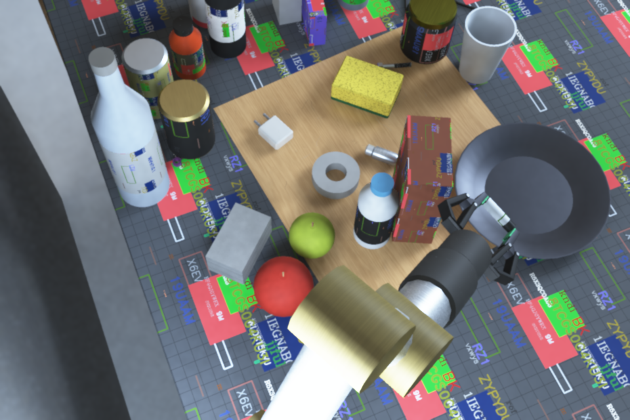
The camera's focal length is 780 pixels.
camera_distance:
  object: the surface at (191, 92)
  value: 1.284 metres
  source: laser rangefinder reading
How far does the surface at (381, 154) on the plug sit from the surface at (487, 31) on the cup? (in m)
Approx. 0.313 metres
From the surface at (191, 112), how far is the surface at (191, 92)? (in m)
Approx. 0.039 metres
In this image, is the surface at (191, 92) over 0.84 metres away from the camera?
Yes
